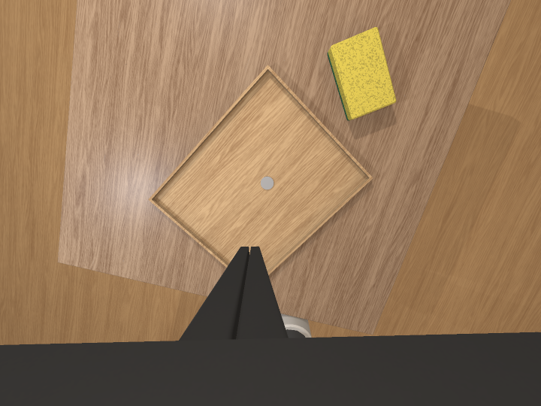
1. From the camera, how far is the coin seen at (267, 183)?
41.4 centimeters
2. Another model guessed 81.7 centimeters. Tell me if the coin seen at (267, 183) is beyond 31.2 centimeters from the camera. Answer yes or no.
Yes
